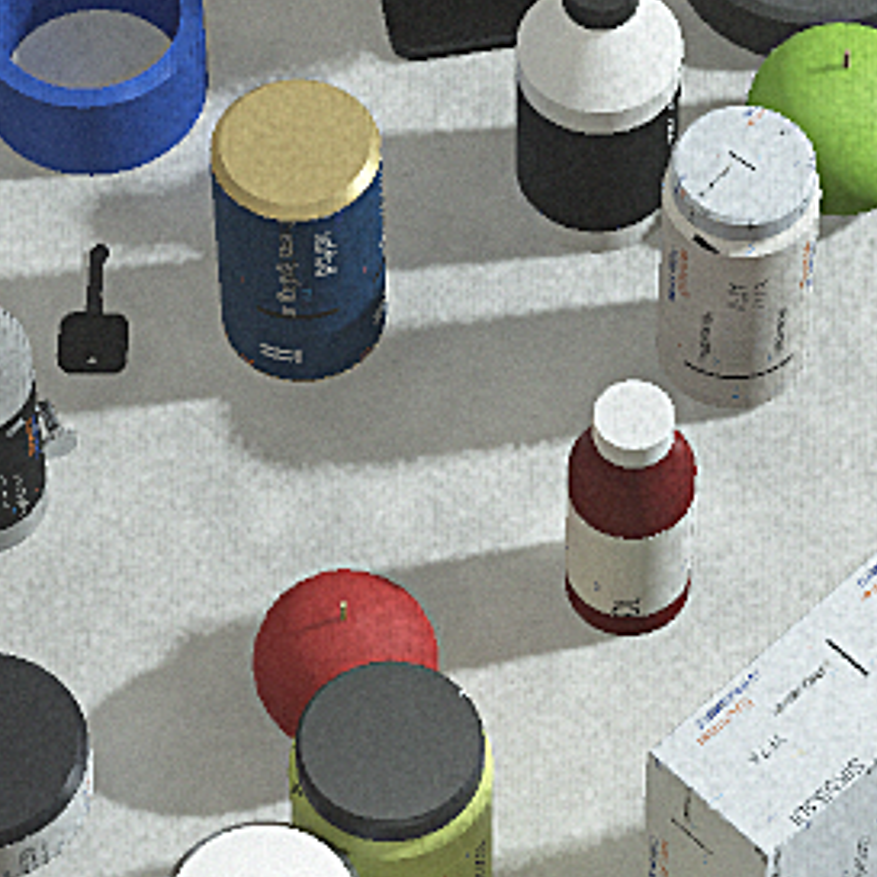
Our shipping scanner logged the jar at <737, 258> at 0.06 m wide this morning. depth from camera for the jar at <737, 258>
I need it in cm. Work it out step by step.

Real size = 6.0 cm (from the question)
Endpoints: (659, 253), (813, 261)
Apparent size = √((813 - 659)² + (261 - 253)²) = 154 px
Focal length ≈ 5380 px
Depth = focal length × real size / apparent size = 5380 × 6.0 / 154 = 209.6 cm
